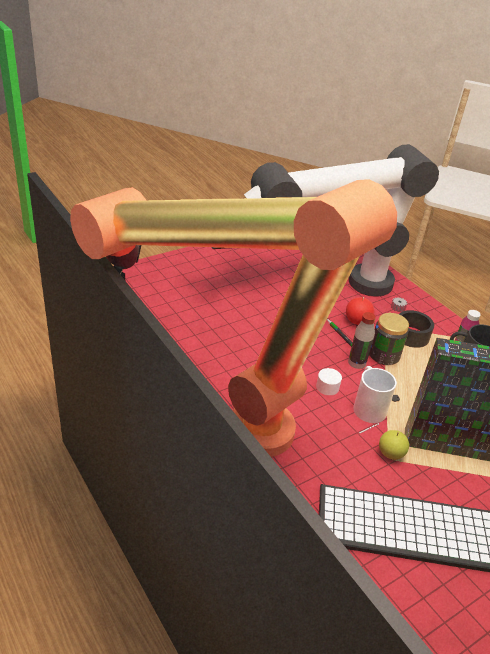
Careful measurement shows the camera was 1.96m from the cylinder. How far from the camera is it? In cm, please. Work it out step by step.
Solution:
Depth ≈ 196.0 cm (your figure)
No estimate is needed, so the answer is 196.0 cm.
